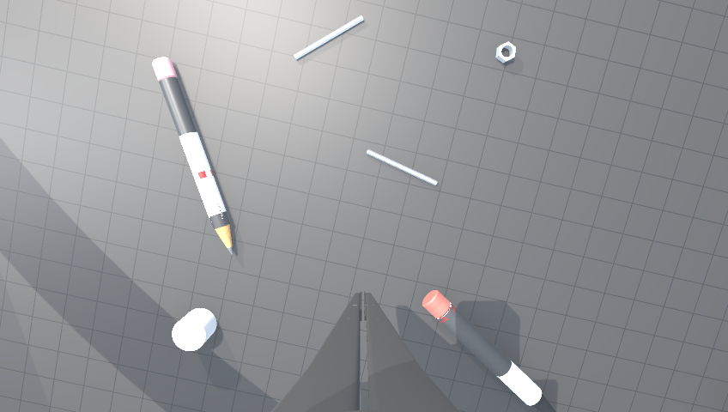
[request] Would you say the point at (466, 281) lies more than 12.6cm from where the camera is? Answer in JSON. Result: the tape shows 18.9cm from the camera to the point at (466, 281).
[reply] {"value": true}
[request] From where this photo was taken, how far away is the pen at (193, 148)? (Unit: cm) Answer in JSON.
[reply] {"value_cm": 17.5}
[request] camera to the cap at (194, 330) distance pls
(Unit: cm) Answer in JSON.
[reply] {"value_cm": 17.8}
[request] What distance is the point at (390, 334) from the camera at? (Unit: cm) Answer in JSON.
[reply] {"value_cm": 9.2}
